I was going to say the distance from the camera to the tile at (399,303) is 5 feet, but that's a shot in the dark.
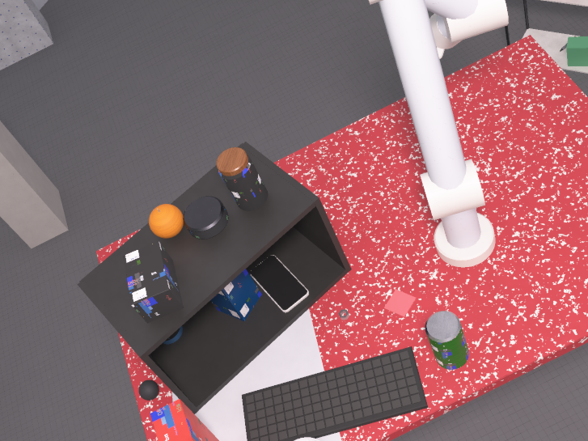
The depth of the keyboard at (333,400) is 5.5 feet.
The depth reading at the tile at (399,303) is 5.9 feet.
